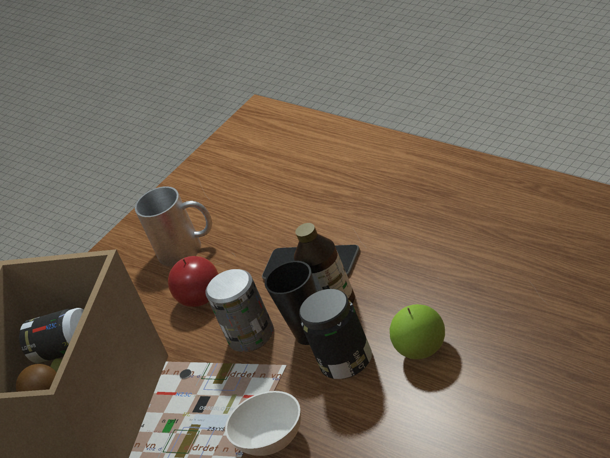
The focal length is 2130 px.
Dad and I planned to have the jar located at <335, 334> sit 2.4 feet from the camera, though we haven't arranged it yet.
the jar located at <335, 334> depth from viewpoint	10 feet
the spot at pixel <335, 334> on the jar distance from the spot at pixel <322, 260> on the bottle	0.5 feet
